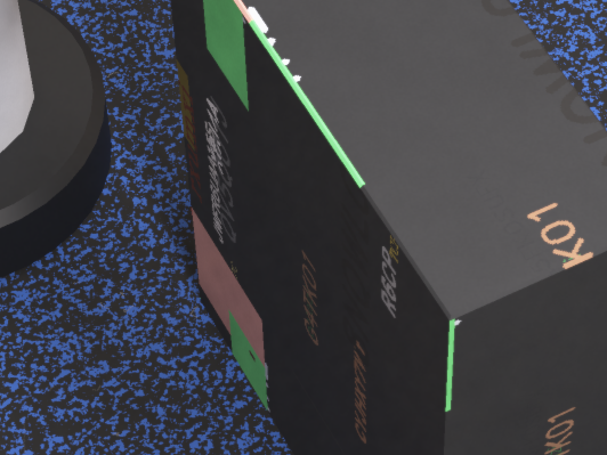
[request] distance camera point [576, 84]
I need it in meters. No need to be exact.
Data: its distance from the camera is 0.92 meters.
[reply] 0.92 meters
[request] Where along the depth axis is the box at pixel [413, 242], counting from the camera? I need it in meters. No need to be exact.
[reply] 0.63 meters
